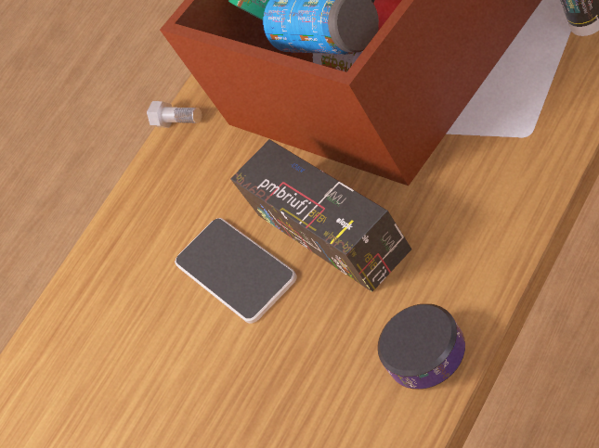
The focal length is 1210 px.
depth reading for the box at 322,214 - 1.3 m
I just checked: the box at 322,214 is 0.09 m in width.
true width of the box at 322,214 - 0.09 m
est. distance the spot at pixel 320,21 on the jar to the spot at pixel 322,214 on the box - 0.22 m
